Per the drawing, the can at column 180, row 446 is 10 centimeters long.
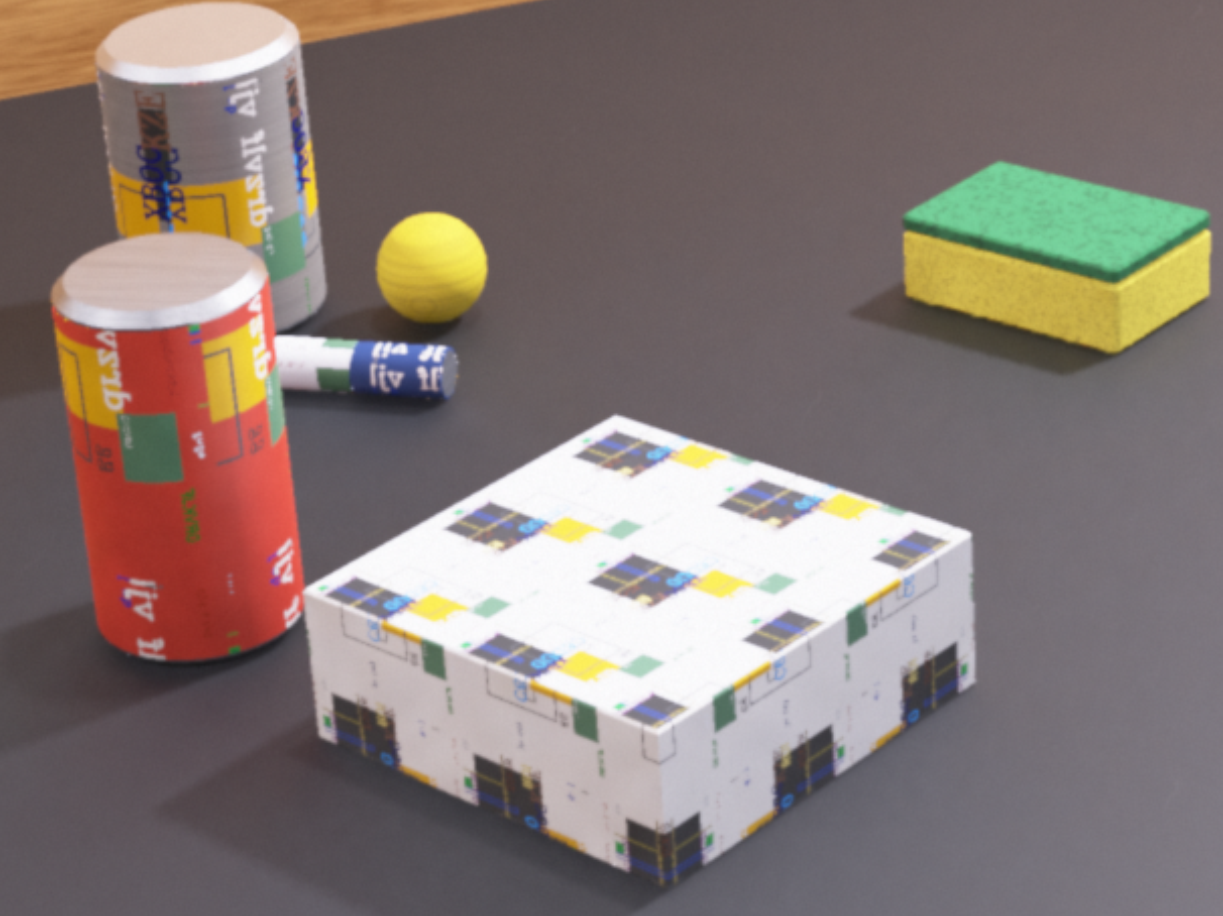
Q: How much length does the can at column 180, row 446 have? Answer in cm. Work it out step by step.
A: Actual span ≈ 10.0 cm (as stated)
So the length is 10.0 cm.
